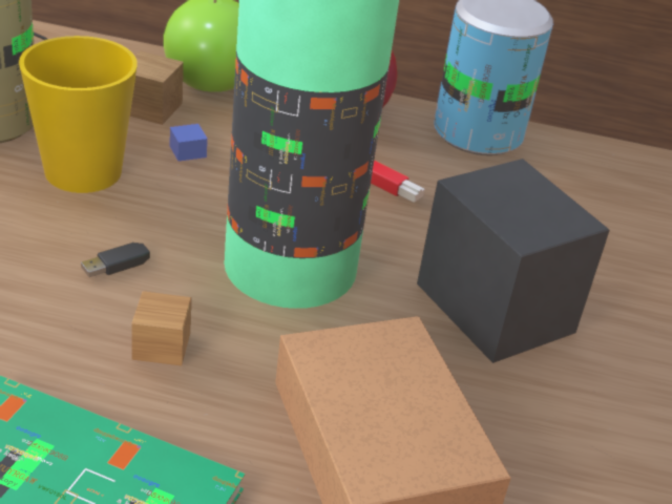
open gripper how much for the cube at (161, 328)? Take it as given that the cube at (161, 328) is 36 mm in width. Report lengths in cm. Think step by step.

Physical size ≈ 3.6 cm (given)
There's nothing to calculate: the width is 3.6 cm.
